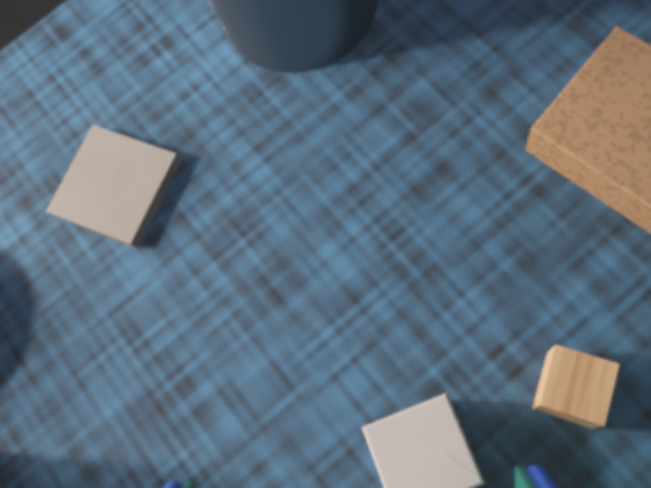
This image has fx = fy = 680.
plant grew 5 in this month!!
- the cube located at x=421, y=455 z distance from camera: 9 in
